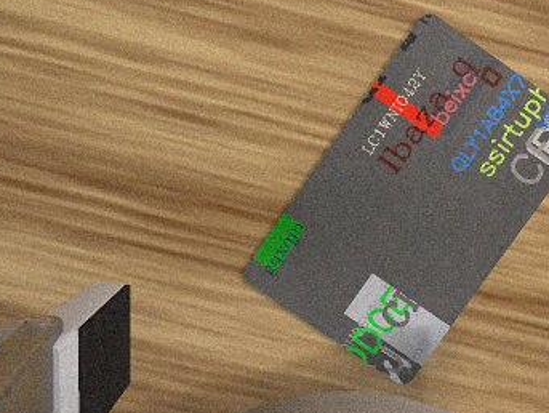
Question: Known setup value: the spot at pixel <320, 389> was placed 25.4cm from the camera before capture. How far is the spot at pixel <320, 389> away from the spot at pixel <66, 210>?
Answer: 11.3cm.

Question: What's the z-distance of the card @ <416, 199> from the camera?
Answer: 23.4cm.

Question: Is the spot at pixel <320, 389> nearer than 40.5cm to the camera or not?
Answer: Yes.

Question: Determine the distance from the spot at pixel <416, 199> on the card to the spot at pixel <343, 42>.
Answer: 6.2cm.

